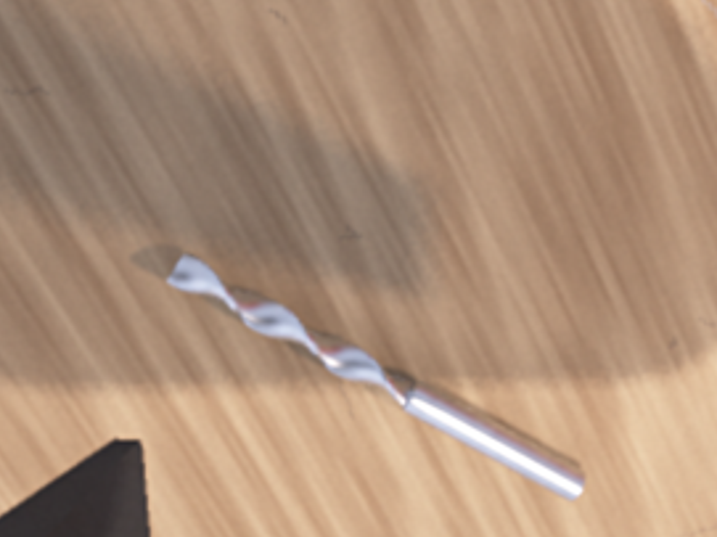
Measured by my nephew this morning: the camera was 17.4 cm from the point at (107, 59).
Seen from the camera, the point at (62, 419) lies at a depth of 19.1 cm.
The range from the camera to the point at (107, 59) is 17.4 cm.
